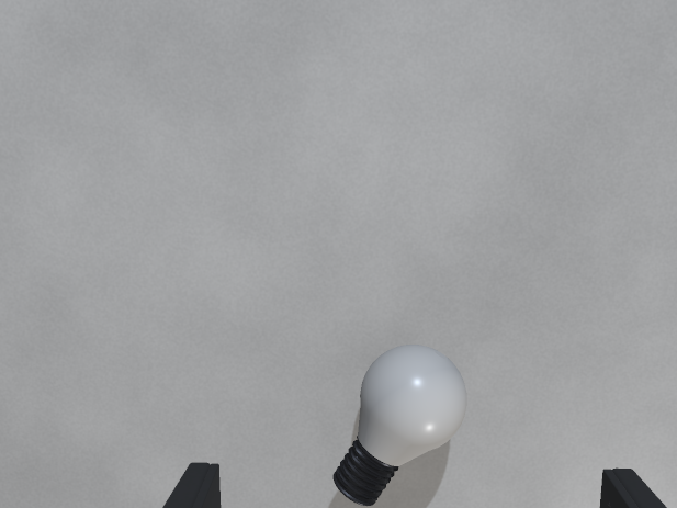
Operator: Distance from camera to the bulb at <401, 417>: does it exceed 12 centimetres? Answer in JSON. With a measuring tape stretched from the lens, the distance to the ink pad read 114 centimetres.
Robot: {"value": true}
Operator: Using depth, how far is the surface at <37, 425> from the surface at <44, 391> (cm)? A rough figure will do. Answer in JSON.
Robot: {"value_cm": 1}
